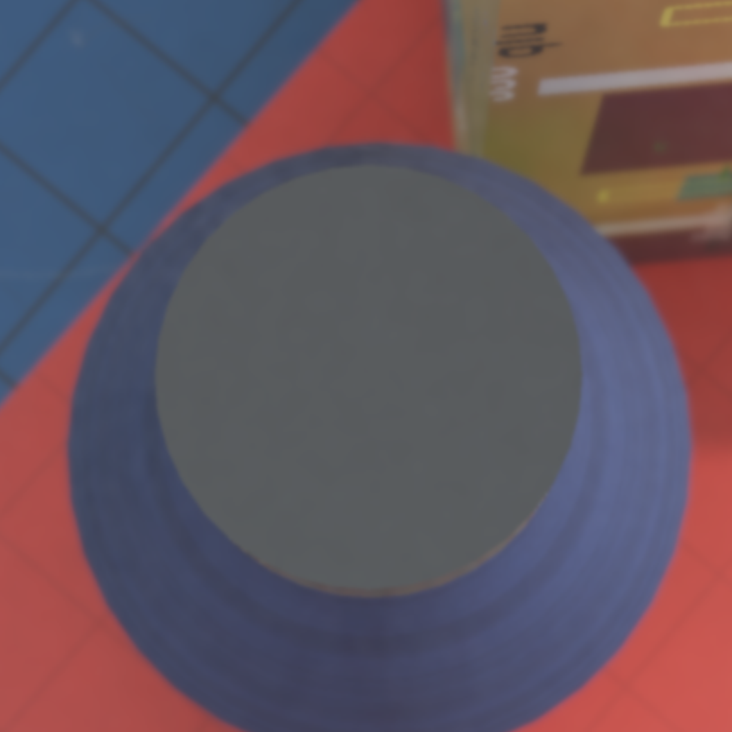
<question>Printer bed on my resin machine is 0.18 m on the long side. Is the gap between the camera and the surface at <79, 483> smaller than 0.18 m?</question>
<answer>no</answer>
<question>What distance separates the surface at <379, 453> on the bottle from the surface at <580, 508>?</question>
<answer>0.032 m</answer>
